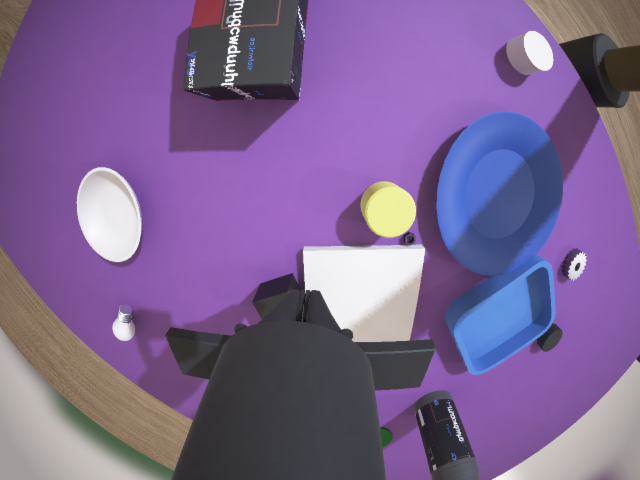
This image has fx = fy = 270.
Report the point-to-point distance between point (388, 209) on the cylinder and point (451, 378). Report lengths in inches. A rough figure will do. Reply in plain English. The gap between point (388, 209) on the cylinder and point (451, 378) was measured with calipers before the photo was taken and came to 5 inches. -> The stated value is 5 inches.
